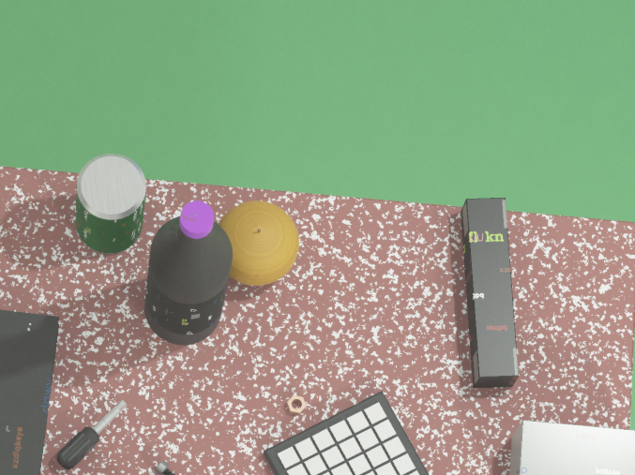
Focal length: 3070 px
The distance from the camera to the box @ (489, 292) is 2.96 m.
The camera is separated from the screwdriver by 2.96 m.
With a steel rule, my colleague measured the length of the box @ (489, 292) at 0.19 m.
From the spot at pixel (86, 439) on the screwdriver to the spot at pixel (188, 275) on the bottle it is 0.24 m.
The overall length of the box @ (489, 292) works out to 0.19 m.
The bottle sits 2.86 m from the camera.
